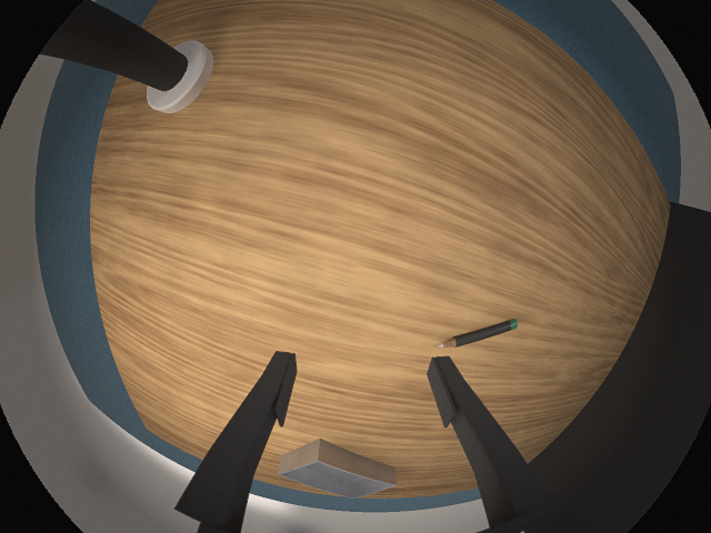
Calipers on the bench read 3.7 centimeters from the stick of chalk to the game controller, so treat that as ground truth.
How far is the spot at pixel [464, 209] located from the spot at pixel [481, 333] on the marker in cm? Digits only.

14.3

